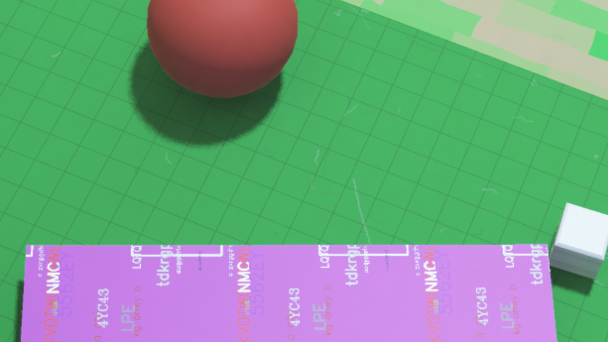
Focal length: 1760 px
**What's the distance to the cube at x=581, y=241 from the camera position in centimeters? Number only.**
72.1

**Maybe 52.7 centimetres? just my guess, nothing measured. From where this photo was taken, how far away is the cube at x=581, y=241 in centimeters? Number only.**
72.1

